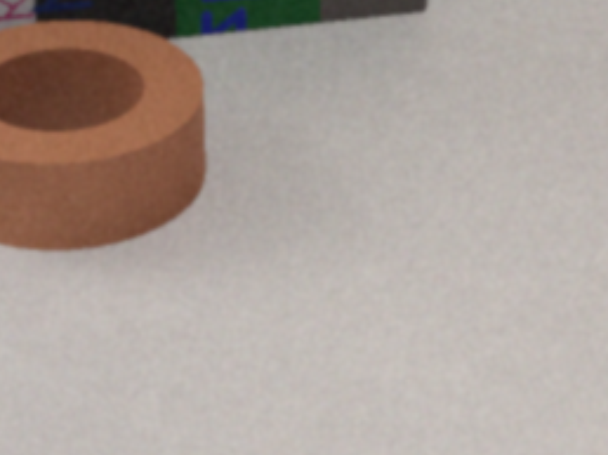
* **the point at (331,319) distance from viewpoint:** 46.9 centimetres.
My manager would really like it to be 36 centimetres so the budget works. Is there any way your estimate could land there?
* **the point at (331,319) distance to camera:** 46.9 centimetres.
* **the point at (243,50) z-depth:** 55.2 centimetres.
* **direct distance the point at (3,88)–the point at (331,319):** 8.8 centimetres.
